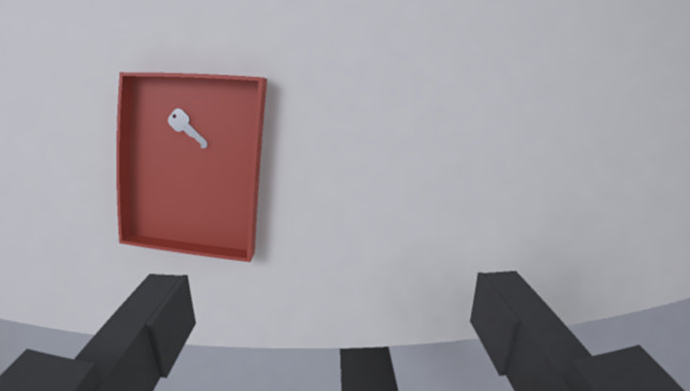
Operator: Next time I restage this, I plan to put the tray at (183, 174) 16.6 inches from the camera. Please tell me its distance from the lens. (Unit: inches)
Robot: 13.7
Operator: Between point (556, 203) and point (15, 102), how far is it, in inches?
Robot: 23.7
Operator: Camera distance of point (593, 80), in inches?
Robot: 13.5
